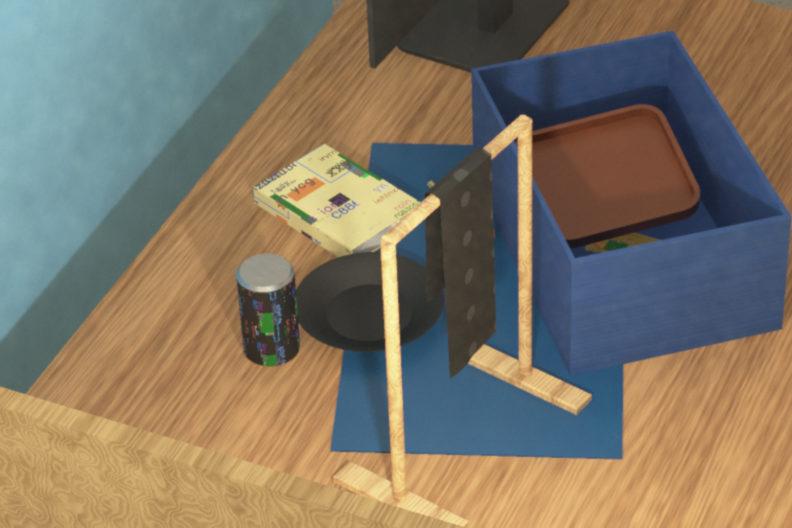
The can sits 9.4ft from the camera.
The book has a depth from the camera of 10.2ft.
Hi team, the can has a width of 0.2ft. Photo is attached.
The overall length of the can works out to 0.4ft.
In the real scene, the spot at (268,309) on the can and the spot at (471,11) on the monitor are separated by 2.3ft, point to point.
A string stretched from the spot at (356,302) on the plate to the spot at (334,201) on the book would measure 0.5ft.
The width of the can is 0.2ft.
